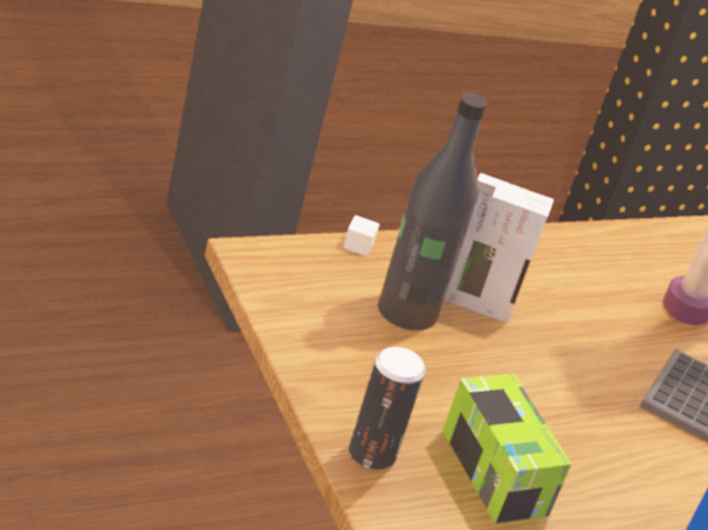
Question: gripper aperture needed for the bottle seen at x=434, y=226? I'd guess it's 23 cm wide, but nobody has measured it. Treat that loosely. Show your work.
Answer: Distance ≈ 170.0 cm
Endpoints: (408, 200), (469, 221)
Apparent size = √((469 − 408)² + (221 − 200)²) = 65 px
Focal length ≈ 1490 px
Real size = distance × apparent size / focal length = 170.0 × 65 / 1490 = 7.4 cm
